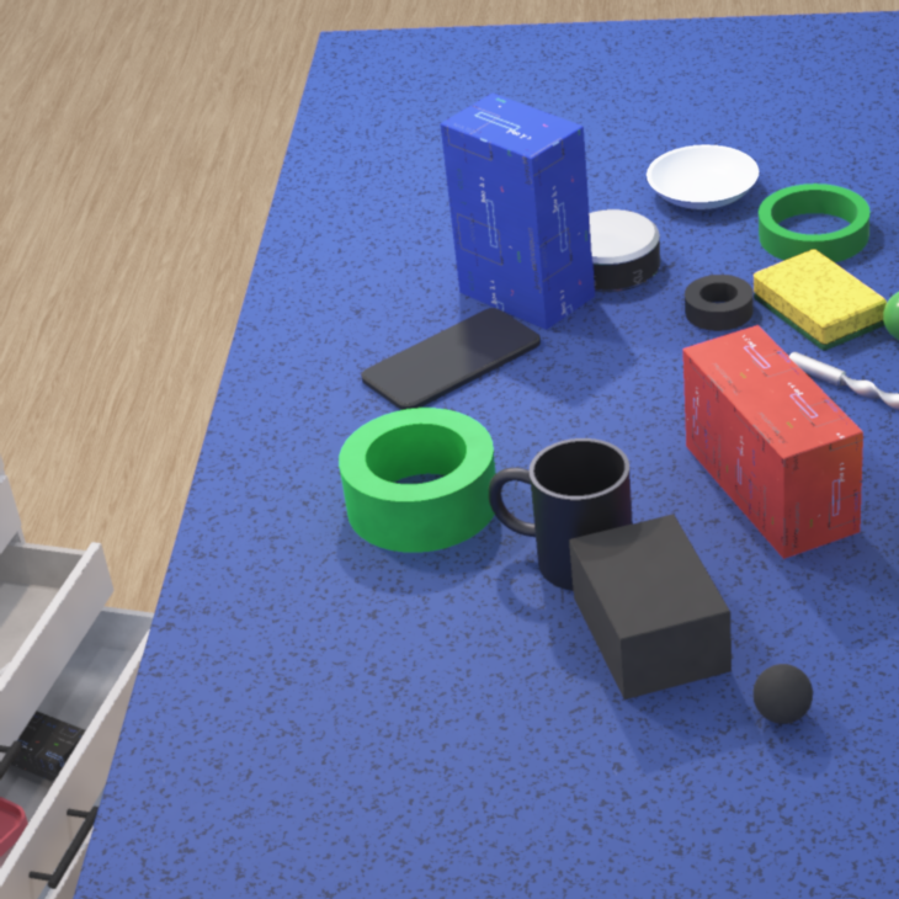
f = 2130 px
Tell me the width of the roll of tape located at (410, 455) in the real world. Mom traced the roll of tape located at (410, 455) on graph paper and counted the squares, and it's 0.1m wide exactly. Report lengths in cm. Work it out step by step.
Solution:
Real span: about 10.0 cm, as given
No estimate is needed, so the answer is 10.0 cm.
